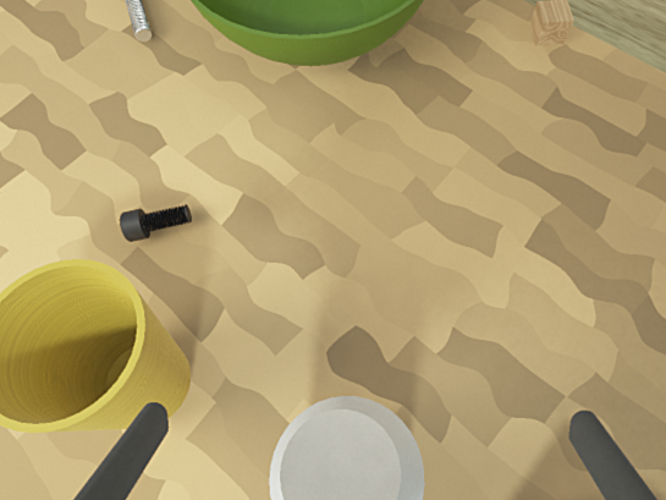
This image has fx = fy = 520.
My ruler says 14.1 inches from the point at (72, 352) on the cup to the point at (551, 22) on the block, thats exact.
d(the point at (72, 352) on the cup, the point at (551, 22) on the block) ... 14.1 inches
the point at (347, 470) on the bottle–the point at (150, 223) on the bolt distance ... 8.9 inches
